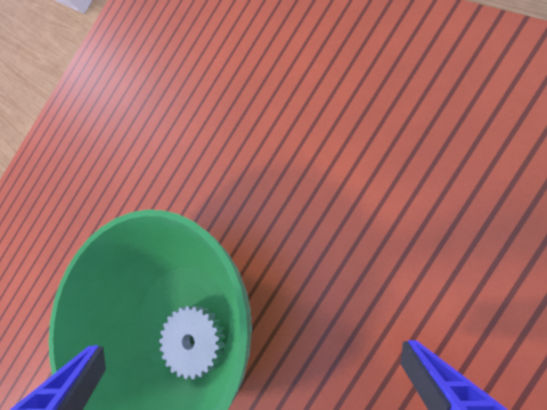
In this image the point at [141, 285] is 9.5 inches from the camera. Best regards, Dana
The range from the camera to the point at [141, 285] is 9.5 inches.
